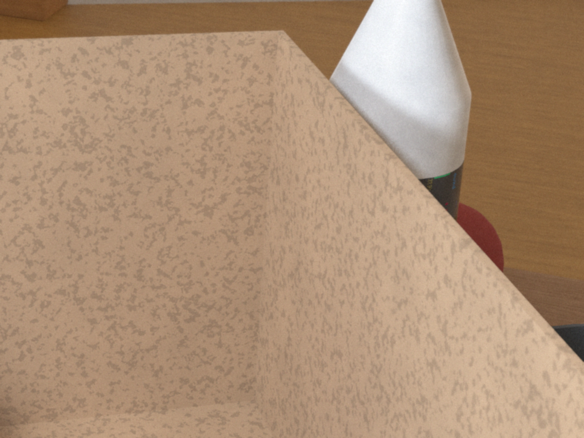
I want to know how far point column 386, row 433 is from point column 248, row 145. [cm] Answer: 20.1
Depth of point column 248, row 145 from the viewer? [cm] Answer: 85.5
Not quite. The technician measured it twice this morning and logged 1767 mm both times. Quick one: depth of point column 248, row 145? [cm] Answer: 176.7
